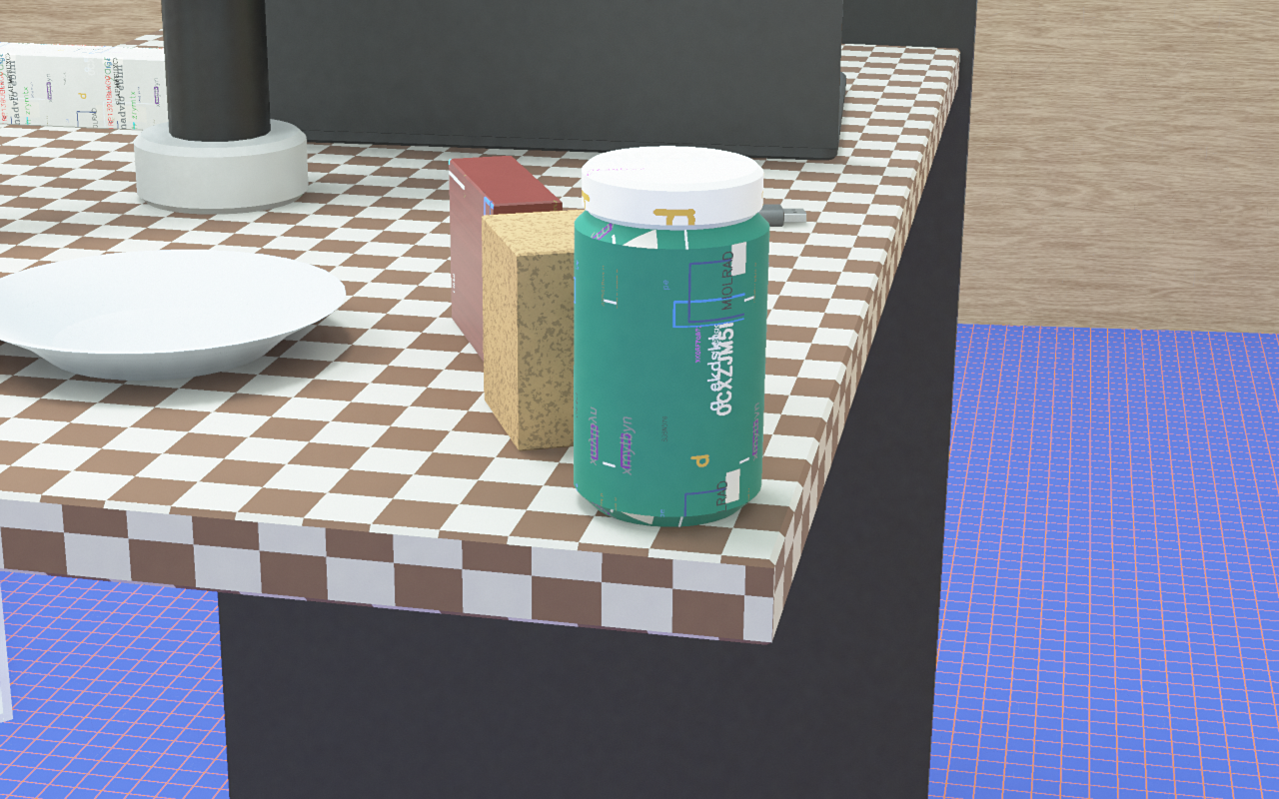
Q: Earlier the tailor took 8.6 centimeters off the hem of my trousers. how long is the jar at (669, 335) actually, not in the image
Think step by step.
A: Depth ≈ 70.0 cm
Endpoints: (671, 147), (671, 526)
Apparent span = 526 - 147 = 379 px
Focal length ≈ 2120 px
Real span = depth × apparent span / focal length = 70.0 × 379 / 2120 = 12.5 cm
